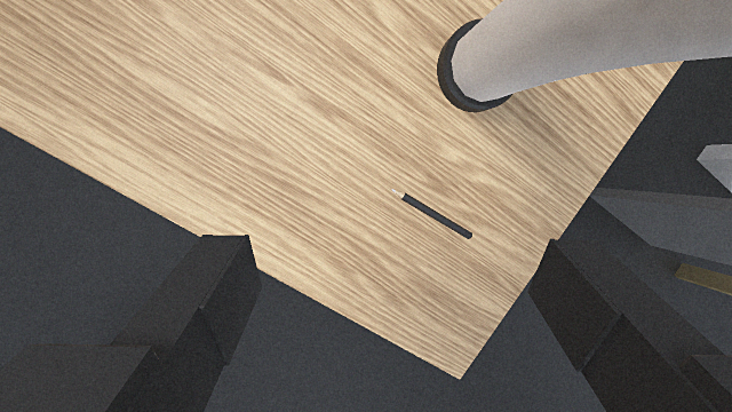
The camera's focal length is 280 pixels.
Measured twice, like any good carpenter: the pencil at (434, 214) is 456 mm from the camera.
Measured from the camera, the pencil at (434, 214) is 456 mm away.
